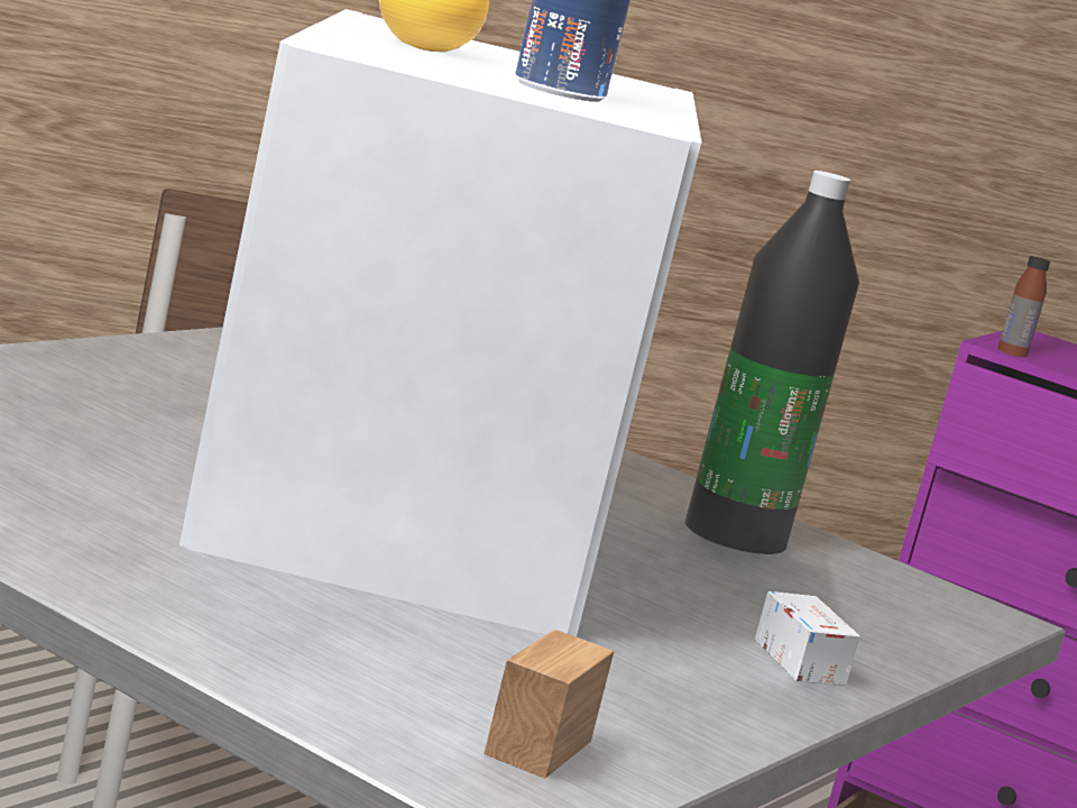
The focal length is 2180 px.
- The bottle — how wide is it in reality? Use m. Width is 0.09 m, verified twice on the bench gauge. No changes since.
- 0.09 m
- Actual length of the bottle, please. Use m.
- ~0.33 m
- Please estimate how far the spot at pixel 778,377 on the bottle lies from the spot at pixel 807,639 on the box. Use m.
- ~0.31 m
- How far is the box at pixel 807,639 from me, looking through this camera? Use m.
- ~1.58 m
